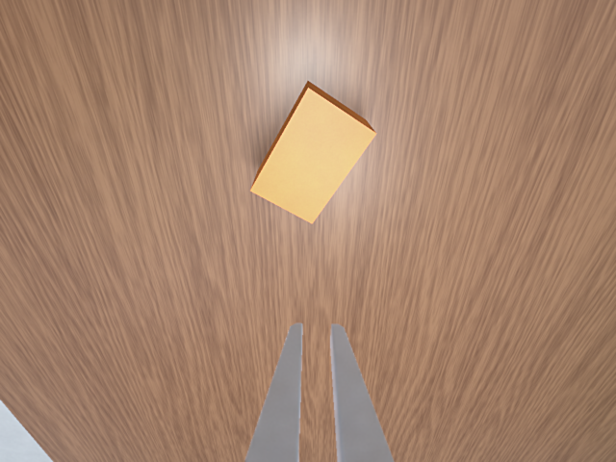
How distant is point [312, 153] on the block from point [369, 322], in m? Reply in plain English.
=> Roughly 0.216 m in a straight line.
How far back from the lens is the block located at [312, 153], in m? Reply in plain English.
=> Close to 0.209 m.
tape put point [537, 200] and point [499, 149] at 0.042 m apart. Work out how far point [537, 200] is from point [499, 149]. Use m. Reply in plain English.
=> It comes to 0.042 m.
